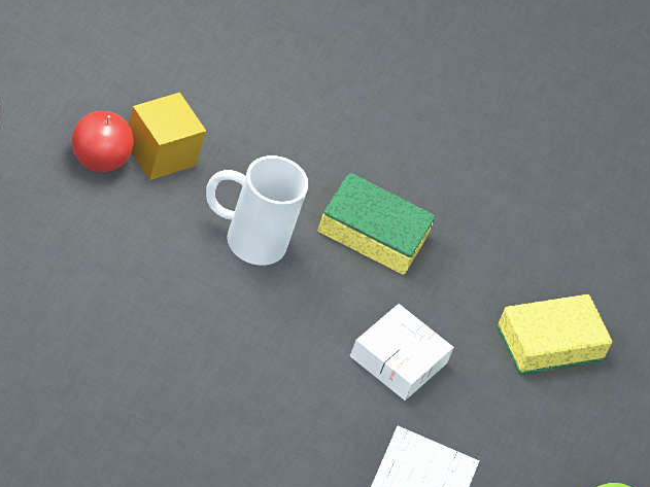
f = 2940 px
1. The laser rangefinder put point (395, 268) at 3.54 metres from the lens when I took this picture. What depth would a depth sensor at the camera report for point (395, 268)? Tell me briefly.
3.54 metres, going by the figure you gave.
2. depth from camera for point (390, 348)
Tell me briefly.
Depth: 3.42 metres.
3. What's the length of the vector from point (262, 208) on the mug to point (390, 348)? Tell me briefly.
0.22 metres
